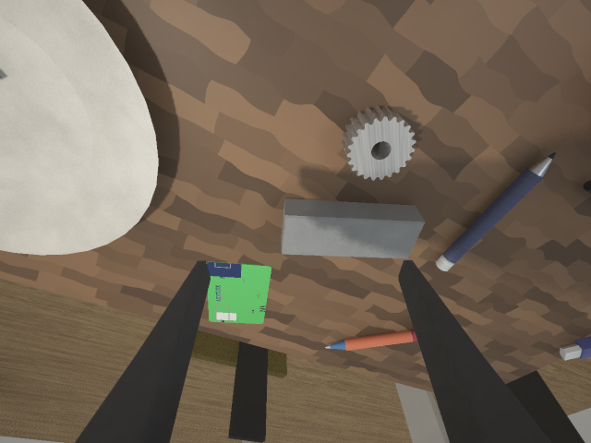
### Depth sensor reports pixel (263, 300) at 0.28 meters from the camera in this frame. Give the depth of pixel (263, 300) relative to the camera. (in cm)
28 cm, as you mentioned.

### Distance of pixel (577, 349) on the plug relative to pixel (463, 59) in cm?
It comes to 39 cm.

